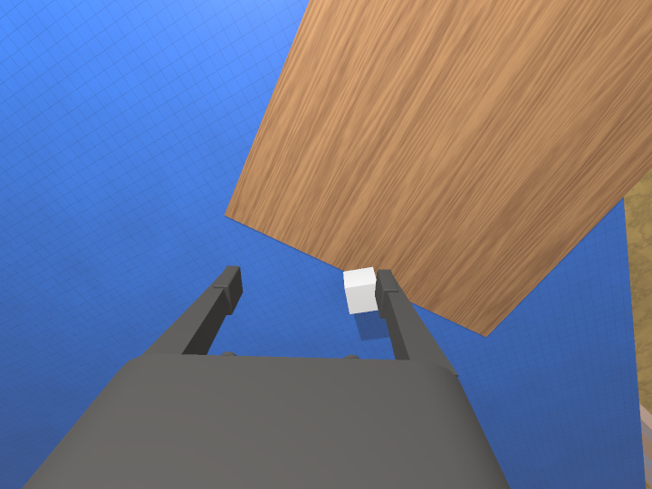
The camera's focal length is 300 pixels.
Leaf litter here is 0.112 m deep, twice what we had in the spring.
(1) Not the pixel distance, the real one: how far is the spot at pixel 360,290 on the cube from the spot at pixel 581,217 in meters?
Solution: 0.208 m
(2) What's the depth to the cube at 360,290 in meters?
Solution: 0.267 m
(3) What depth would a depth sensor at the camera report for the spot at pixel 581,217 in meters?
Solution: 0.266 m
